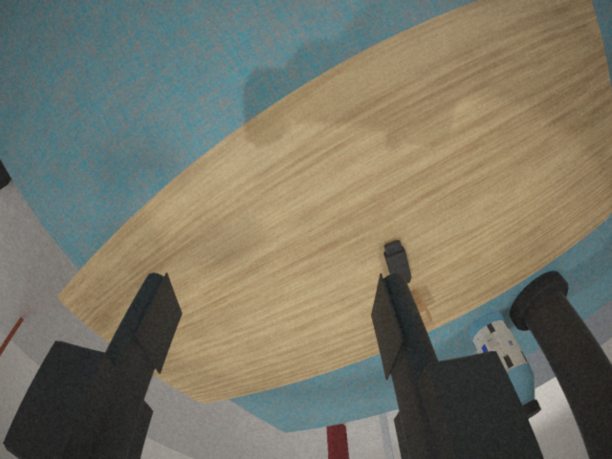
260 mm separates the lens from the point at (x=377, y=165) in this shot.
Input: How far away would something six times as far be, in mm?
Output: 1560
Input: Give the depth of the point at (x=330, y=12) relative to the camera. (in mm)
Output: 187
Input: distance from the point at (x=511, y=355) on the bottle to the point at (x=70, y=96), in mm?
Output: 636
